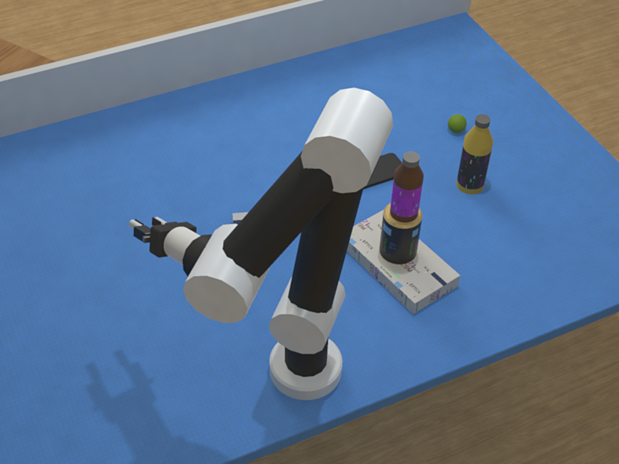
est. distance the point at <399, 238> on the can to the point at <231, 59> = 0.73 meters
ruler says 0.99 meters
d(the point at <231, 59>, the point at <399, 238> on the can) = 0.99 meters
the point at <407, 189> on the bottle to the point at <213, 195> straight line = 0.66 meters
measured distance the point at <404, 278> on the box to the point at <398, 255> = 0.06 meters
